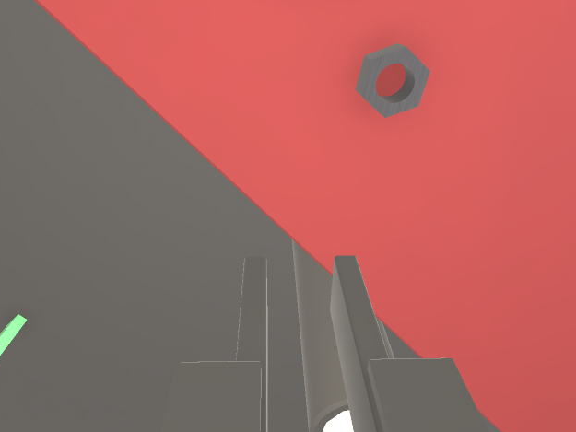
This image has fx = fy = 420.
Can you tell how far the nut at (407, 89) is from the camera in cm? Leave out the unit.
22.8
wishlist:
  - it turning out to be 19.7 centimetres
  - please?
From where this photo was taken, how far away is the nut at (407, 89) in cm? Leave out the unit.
22.8
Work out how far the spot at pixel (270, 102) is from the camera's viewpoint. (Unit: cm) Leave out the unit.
23.9
